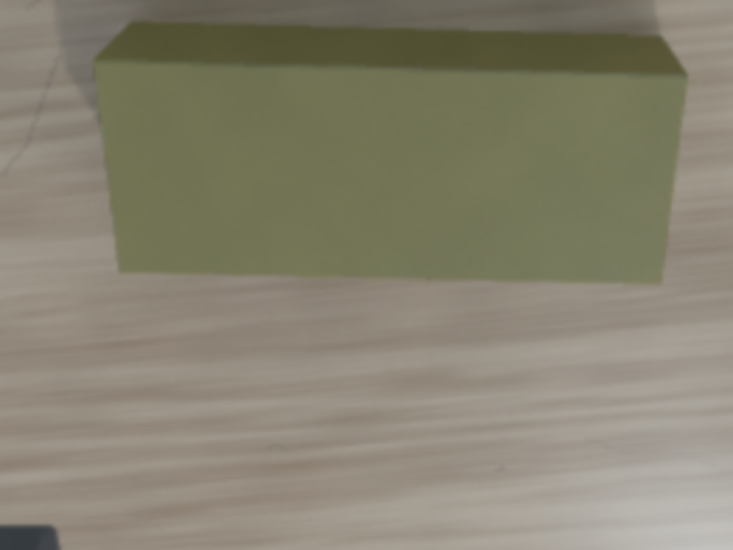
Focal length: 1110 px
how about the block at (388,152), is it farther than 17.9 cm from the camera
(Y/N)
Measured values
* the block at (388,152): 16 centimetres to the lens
N.
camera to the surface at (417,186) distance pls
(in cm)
Roughly 16.2 cm.
